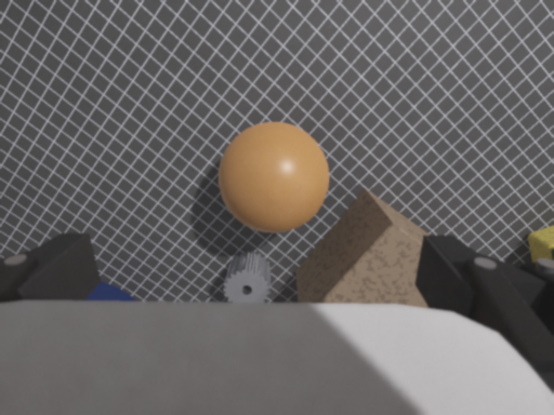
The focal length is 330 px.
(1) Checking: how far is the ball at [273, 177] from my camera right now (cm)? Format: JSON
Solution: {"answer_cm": 14.4}
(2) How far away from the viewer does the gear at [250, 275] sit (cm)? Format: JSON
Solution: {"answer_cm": 19.9}
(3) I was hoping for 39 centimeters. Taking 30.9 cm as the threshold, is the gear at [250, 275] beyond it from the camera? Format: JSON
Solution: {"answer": false}
